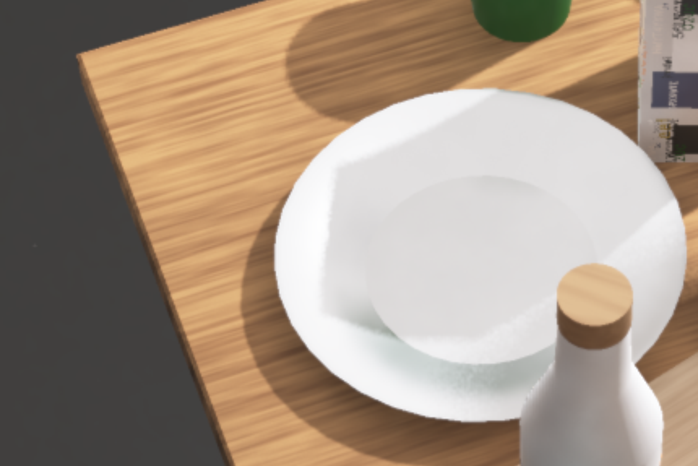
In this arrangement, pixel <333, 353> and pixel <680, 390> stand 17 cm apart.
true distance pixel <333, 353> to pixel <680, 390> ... 17 cm
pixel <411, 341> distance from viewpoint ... 139.6 cm
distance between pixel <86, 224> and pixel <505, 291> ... 91.1 cm
